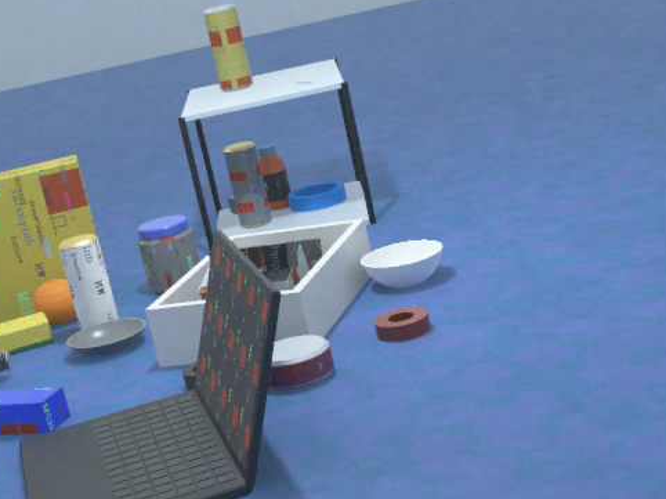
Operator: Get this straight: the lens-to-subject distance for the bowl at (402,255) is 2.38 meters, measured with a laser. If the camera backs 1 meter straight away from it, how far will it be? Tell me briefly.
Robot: Going by the figure you gave, it's 3.38 meters.
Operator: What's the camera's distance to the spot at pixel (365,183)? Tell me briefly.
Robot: In camera coordinates, the spot at pixel (365,183) has a depth of 2.72 meters.
